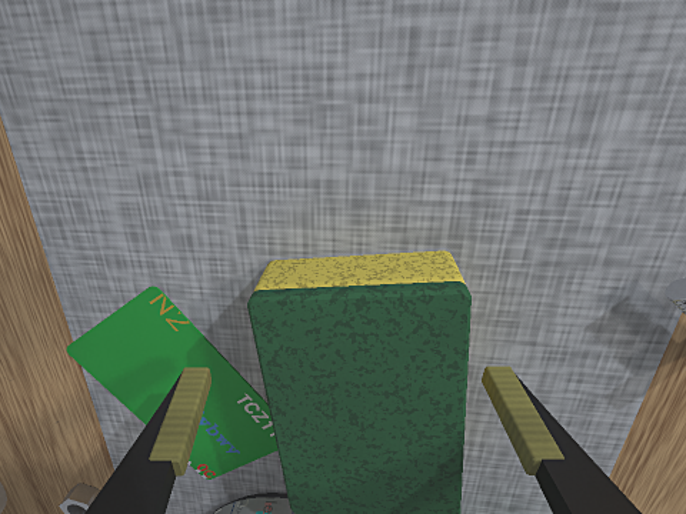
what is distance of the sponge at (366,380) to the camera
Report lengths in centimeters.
11.2 cm
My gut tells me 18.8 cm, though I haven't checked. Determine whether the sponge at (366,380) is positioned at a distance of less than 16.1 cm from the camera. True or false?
true
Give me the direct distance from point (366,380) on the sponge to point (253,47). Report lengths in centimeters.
9.5 cm
